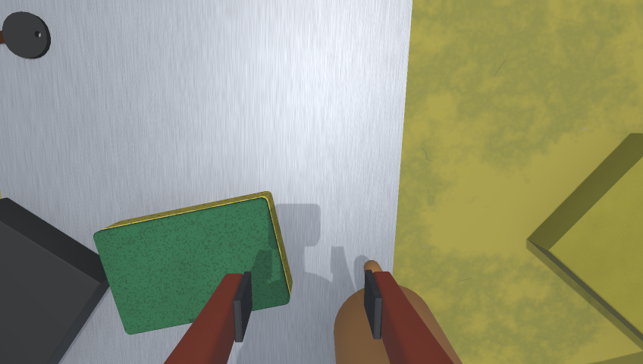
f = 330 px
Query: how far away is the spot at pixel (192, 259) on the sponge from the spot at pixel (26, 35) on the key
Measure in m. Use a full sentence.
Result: The straight-line distance between the spot at pixel (26, 35) on the key and the spot at pixel (192, 259) on the sponge is 0.177 m.
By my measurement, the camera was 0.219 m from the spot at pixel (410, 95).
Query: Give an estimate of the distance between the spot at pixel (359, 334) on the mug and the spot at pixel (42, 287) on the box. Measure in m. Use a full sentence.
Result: As the crow flies, the spot at pixel (359, 334) on the mug to the spot at pixel (42, 287) on the box is 0.207 m.
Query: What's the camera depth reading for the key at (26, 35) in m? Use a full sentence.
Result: The camera sees the key at (26, 35) at a depth of 0.207 m.
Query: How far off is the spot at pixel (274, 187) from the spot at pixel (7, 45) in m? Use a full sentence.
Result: The spot at pixel (7, 45) and the spot at pixel (274, 187) are 0.191 m apart.
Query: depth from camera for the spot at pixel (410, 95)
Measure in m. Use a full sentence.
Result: The scene depth at the spot at pixel (410, 95) is 0.219 m.
